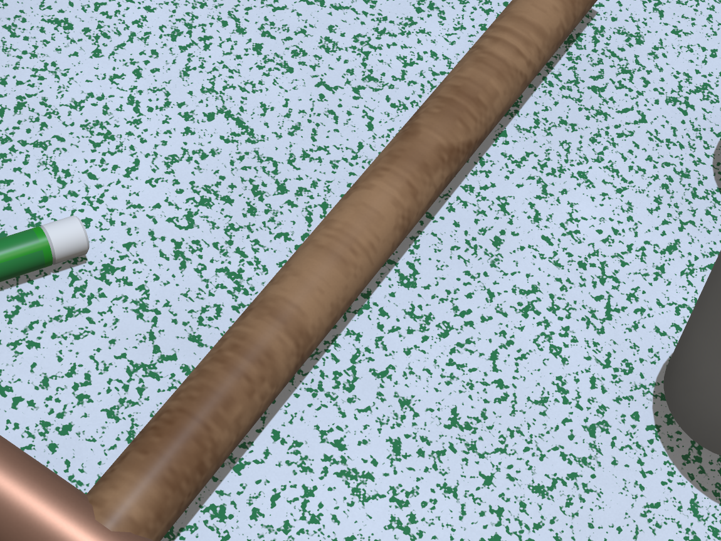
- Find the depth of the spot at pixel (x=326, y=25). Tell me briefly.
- Close to 0.596 m.
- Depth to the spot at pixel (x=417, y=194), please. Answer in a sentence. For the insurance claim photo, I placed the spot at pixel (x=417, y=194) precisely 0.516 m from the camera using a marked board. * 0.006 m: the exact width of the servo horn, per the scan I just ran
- It's 0.516 m away.
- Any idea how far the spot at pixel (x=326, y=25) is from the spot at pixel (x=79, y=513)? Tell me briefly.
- 0.221 m
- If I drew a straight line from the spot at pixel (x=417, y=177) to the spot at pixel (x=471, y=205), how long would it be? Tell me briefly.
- Straight line: 0.035 m.
